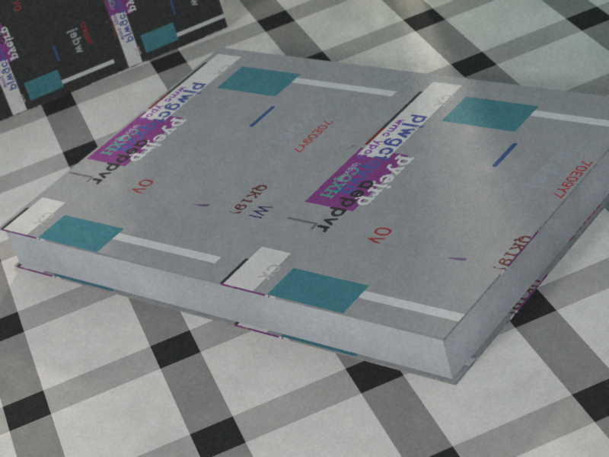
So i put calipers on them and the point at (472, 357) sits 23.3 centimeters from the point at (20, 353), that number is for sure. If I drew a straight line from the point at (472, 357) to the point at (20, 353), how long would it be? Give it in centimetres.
Based on your figure, 23.3 centimeters.
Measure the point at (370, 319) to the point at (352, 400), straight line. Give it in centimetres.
3.6 centimeters
